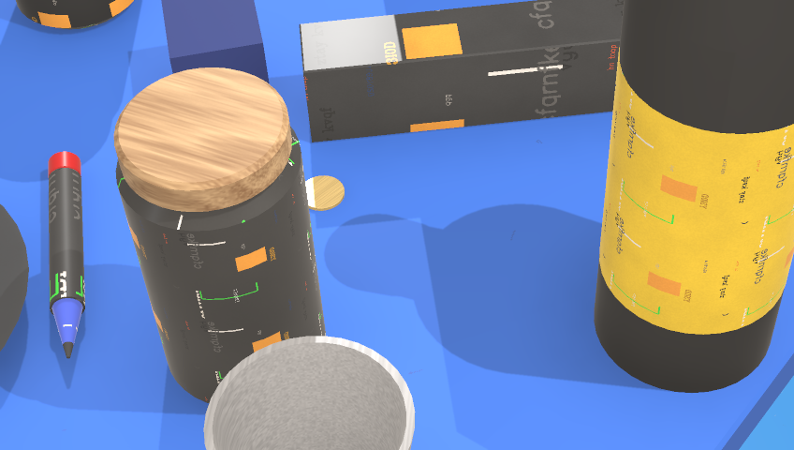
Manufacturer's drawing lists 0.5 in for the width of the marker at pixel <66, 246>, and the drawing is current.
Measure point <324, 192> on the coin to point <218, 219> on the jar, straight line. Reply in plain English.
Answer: The straight-line distance between point <324, 192> on the coin and point <218, 219> on the jar is 5.7 in.
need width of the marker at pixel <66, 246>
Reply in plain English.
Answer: Width-wise, the marker at pixel <66, 246> comes in at 0.5 in.
